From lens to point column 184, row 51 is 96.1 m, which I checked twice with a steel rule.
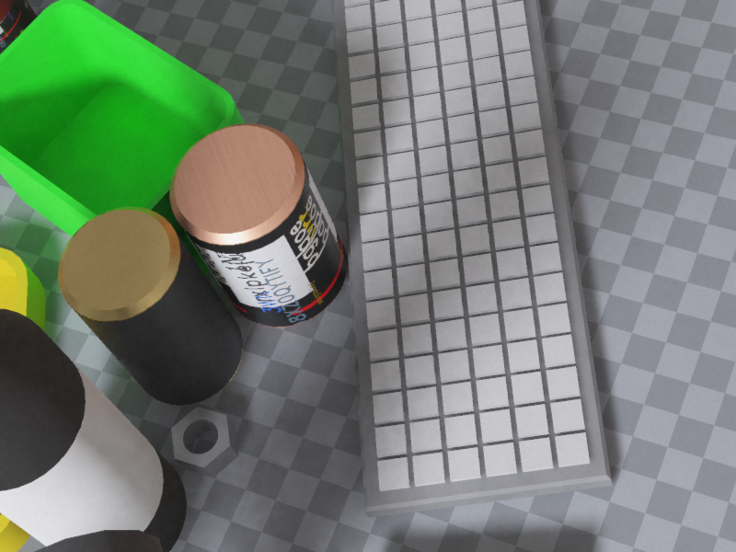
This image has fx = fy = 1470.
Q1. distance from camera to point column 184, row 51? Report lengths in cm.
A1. About 96.1 centimeters, going by the photo. Is 96.1 m a typo?

